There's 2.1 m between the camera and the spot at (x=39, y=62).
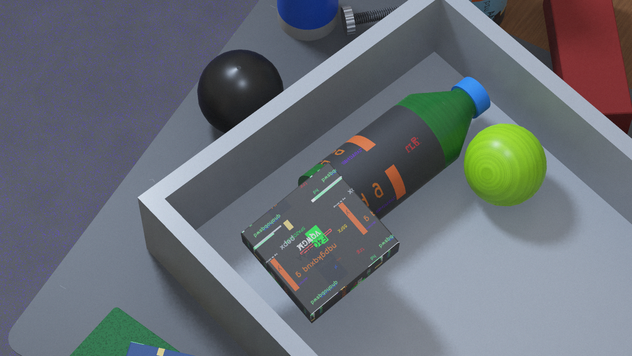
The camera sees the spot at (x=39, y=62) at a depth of 2.1 m.
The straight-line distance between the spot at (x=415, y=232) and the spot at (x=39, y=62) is 1.12 m.
